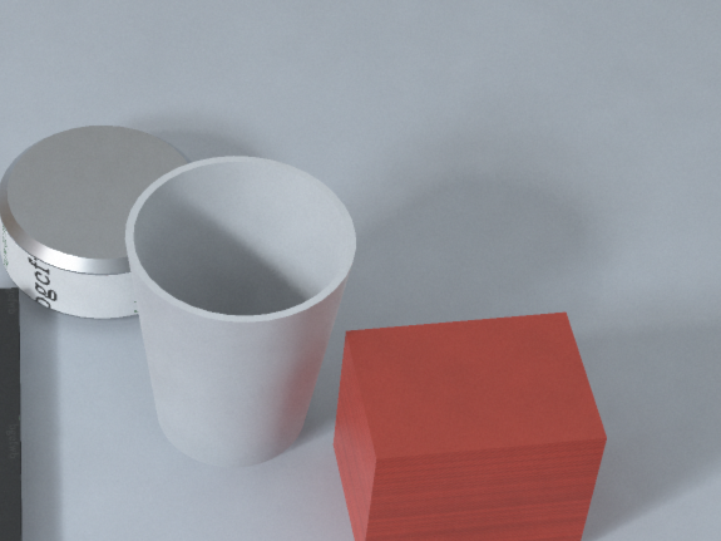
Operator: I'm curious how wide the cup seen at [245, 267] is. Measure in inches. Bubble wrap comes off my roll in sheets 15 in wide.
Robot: around 3 in
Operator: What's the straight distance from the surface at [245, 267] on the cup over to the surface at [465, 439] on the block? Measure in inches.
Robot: around 5 in
